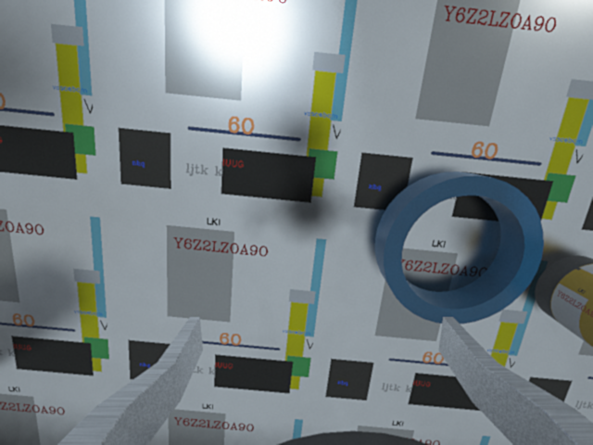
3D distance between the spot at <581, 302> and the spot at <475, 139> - 12 cm
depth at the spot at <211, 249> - 22 cm
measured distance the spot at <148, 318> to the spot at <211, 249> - 8 cm
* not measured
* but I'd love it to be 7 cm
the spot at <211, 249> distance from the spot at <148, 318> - 8 cm
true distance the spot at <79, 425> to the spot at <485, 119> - 24 cm
